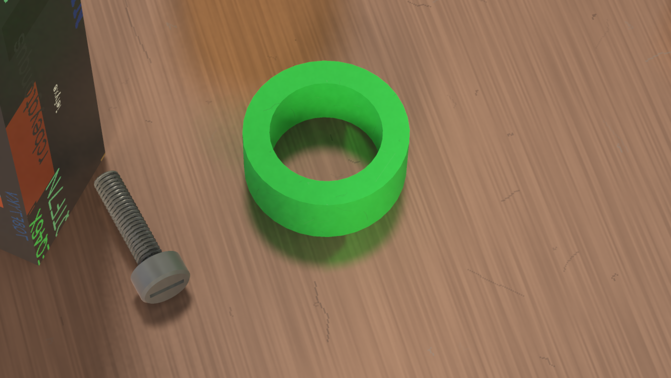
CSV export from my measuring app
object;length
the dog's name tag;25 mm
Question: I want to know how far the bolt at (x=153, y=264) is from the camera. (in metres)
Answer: 0.568 metres.

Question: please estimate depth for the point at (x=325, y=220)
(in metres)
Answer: 0.581 metres.

